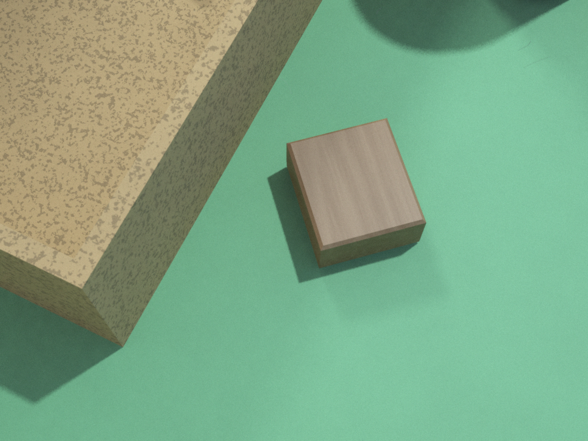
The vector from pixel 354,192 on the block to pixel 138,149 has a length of 10 cm.
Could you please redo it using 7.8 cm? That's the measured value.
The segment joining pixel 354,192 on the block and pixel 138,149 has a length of 7.8 cm.
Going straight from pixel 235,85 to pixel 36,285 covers 8.5 cm.
